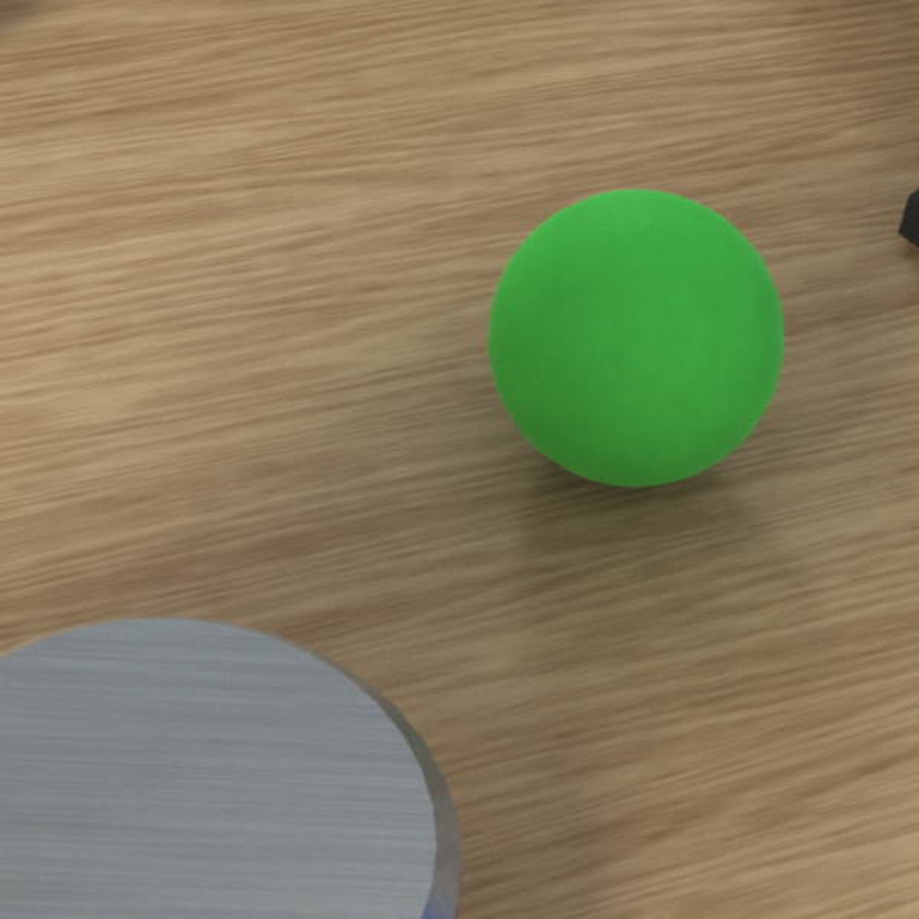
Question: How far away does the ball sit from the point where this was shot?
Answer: Around 39.9 cm

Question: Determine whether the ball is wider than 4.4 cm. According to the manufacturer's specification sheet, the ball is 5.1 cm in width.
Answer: Yes

